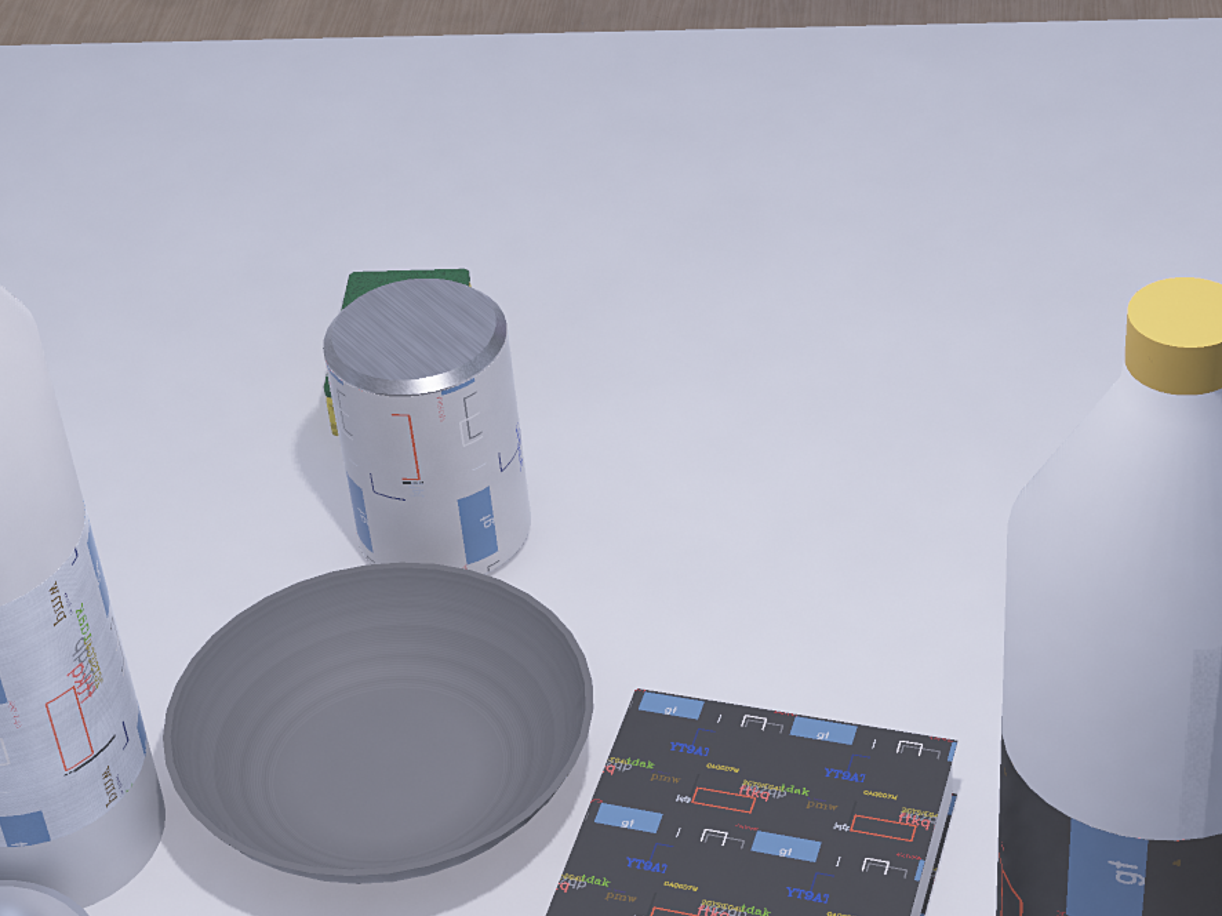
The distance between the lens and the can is 1055mm.
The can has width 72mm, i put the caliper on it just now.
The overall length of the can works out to 117mm.
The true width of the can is 72mm.
